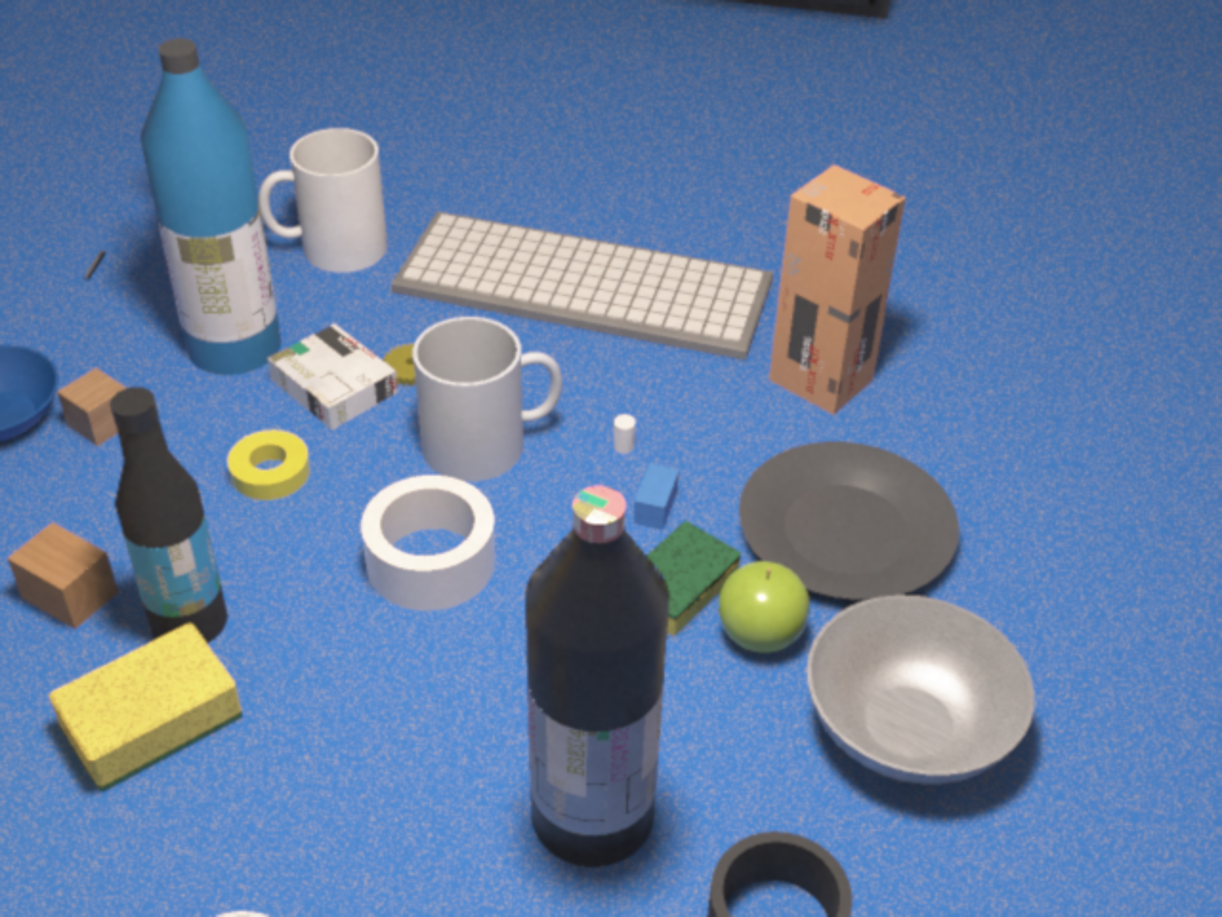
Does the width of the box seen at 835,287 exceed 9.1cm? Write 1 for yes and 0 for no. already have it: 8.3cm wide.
0
